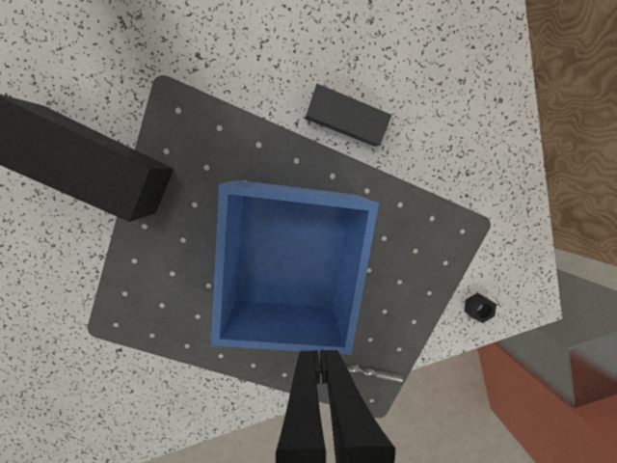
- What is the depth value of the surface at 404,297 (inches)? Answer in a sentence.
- The depth of the surface at 404,297 is 14 inches.
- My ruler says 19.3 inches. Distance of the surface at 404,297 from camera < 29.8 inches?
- yes
